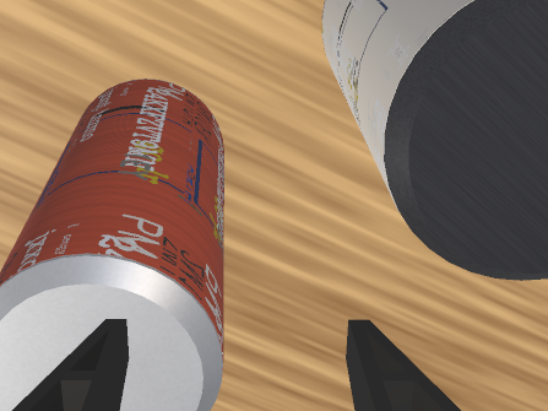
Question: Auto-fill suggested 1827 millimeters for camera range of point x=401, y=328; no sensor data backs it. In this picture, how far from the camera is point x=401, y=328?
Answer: Somewhere near 321 millimeters.

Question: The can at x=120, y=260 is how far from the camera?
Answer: I'd say 154 millimeters.

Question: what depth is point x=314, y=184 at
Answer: Maybe 292 millimeters.

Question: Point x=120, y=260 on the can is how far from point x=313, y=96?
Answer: Approximately 140 millimeters.

